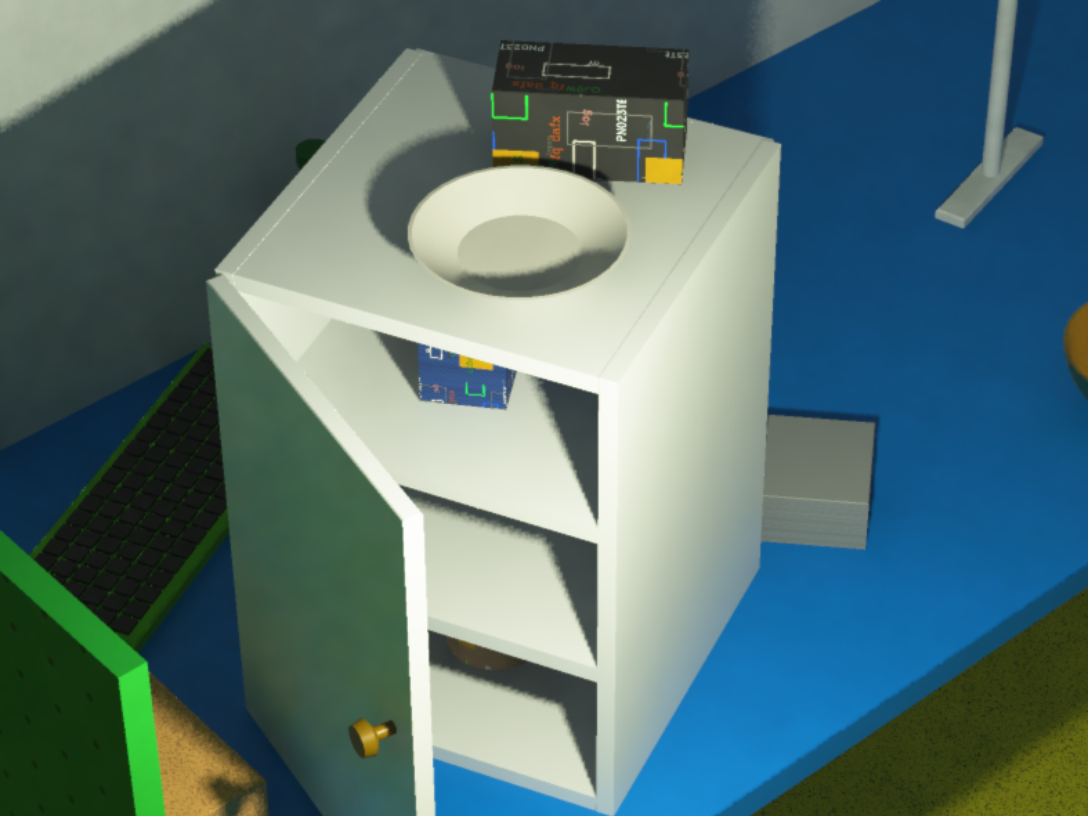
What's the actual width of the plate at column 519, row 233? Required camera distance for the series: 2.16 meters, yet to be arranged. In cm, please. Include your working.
Depth ~ 224.4 cm
Edges: (408, 233), (631, 233)
Size in pixels = 631 - 408 = 223 px
Focal length ~ 3250 px
Real size = depth * size in pixels / focal length = 224.4 * 223 / 3250 = 15.4 cm
